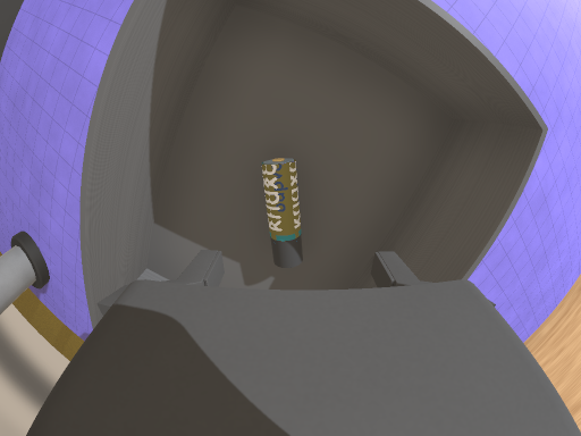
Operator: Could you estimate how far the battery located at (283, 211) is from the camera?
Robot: 14.3 cm
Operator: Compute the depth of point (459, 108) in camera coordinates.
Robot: 11.2 cm
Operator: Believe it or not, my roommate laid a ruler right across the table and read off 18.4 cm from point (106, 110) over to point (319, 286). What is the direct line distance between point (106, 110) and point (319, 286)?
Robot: 18.4 cm
